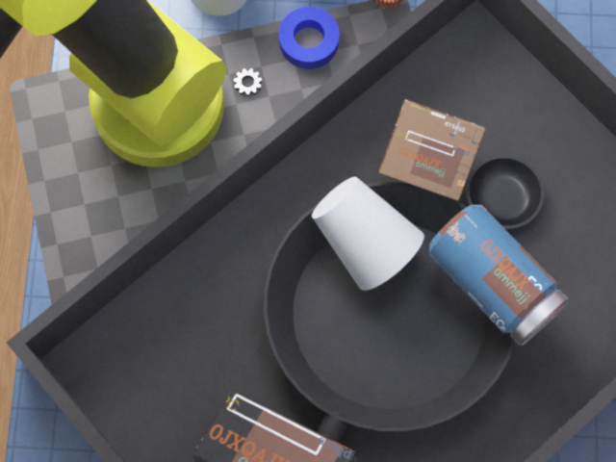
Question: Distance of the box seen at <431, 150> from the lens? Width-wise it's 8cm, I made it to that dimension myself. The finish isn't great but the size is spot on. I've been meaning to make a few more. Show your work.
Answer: Real size ≈ 8.0 cm (given)
Edges: (392, 136), (472, 164)
Apparent size = √((472 − 392)² + (164 − 136)²) = 85 px
Focal length ≈ 1320 px
Depth = focal length × real size ÷ apparent size = 1320 × 8.0 ÷ 85 = 124.2 cm
